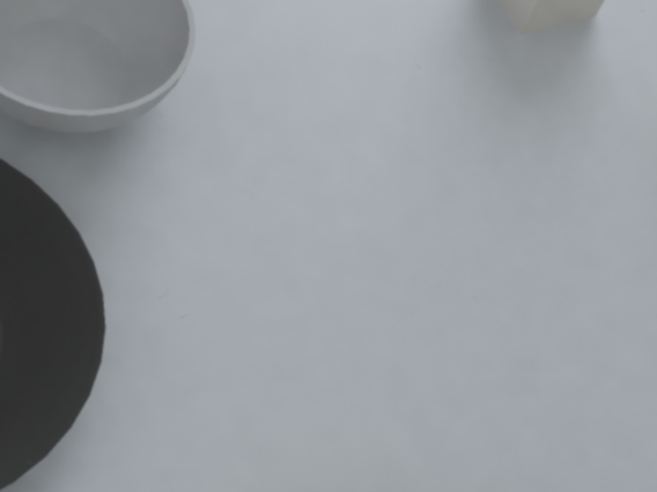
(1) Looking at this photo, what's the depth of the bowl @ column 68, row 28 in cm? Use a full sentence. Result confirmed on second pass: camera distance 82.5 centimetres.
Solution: Relative to the camera, the bowl @ column 68, row 28 sits at a depth of 82.5 centimetres.
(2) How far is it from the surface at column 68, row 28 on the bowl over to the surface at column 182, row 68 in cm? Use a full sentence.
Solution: Measured in 3D, the distance from the surface at column 68, row 28 on the bowl to the surface at column 182, row 68 is 8.2 centimetres.
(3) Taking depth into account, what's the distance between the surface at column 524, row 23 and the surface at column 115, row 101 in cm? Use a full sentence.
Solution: As the crow flies, the surface at column 524, row 23 to the surface at column 115, row 101 is 23.7 centimetres.
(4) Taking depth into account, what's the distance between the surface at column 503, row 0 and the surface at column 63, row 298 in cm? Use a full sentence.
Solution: A straight line from the surface at column 503, row 0 to the surface at column 63, row 298 would be 32.7 centimetres long.
